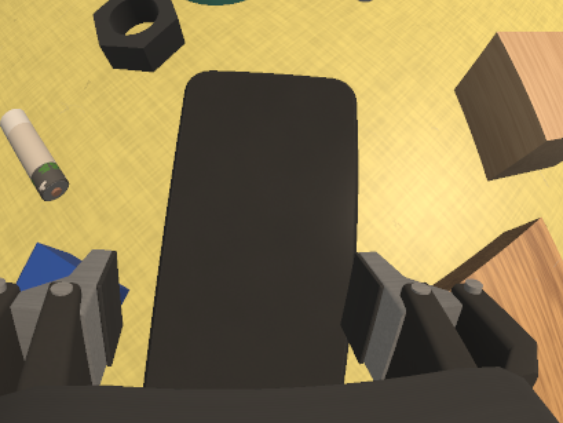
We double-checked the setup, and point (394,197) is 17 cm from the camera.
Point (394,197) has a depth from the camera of 17 cm.
